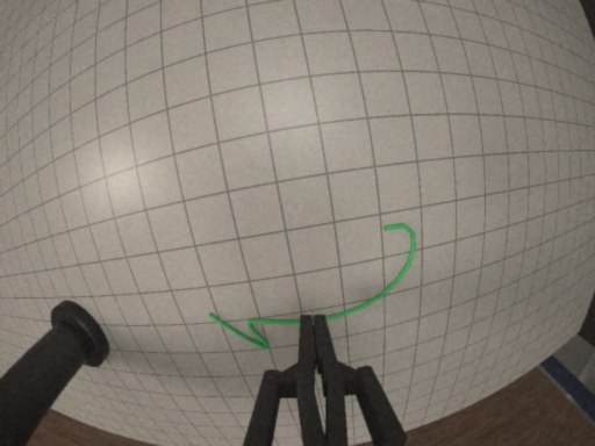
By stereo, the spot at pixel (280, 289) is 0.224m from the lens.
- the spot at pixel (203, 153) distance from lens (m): 0.193
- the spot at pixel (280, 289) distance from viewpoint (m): 0.224
